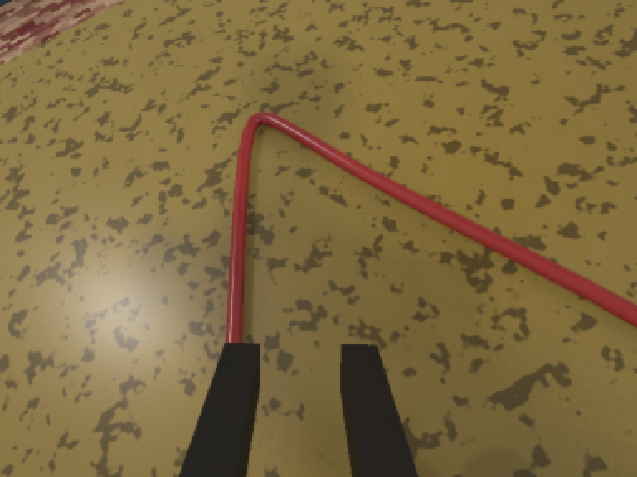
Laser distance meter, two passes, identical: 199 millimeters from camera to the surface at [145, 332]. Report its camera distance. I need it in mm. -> 199 millimeters
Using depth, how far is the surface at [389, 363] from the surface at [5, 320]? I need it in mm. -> 171 millimeters
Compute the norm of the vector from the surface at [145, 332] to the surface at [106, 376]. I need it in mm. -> 22 millimeters
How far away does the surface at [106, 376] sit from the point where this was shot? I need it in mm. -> 192 millimeters
